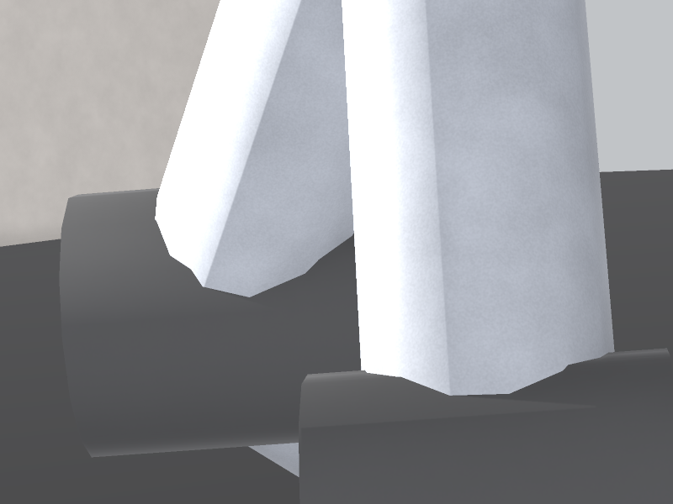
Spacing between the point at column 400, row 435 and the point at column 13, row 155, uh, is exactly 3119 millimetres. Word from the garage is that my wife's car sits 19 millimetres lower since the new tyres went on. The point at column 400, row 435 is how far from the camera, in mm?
537 millimetres.
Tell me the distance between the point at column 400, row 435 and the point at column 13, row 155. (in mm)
3119 millimetres.
